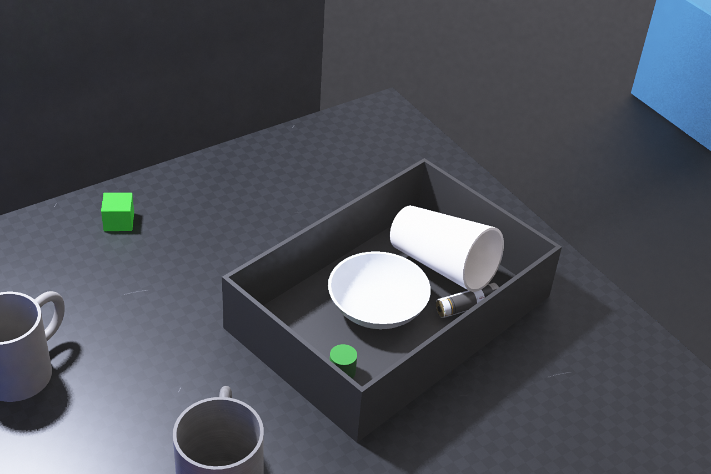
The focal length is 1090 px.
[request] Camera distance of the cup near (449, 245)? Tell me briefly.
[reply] It's about 1.148 meters away.
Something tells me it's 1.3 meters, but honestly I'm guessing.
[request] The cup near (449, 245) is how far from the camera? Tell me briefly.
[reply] 1.148 meters from the camera.
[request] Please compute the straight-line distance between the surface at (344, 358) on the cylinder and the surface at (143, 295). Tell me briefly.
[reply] Roughly 0.242 meters in a straight line.
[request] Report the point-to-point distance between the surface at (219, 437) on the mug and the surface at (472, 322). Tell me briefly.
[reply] About 0.279 meters apart.
